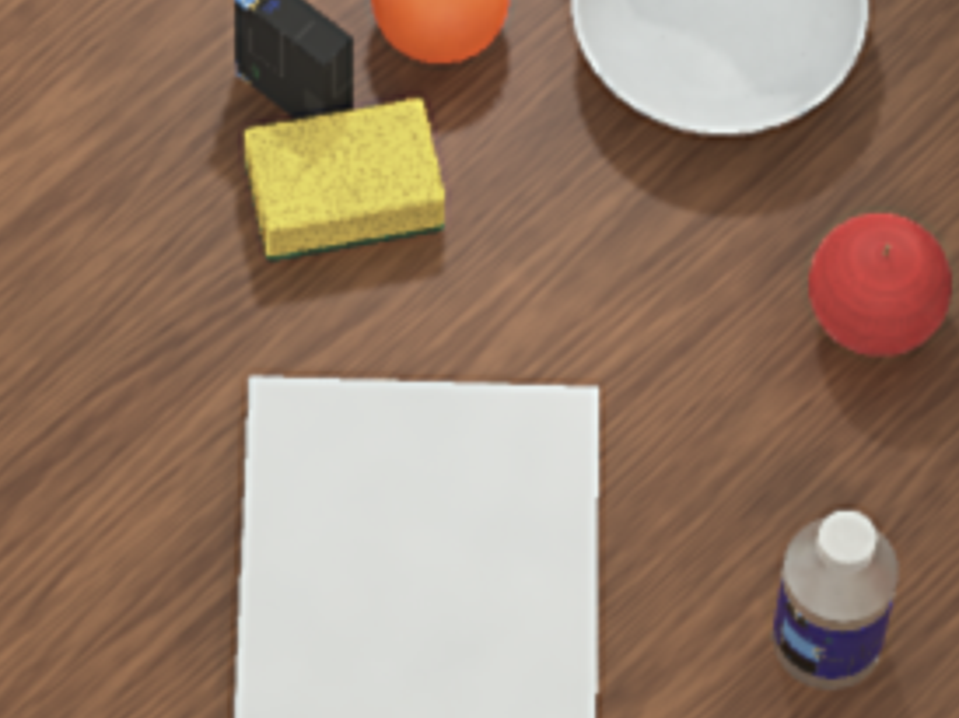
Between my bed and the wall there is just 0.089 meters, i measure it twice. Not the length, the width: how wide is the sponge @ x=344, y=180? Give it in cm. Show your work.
Depth ≈ 314.5 cm
Edges: (255, 196), (434, 163)
Span in the image = √((434 − 255)² + (196 − 163)²) = 182 px
Focal length ≈ 5570 px
True span = depth × span in the image / focal length = 314.5 × 182 / 5570 = 10.3 cm
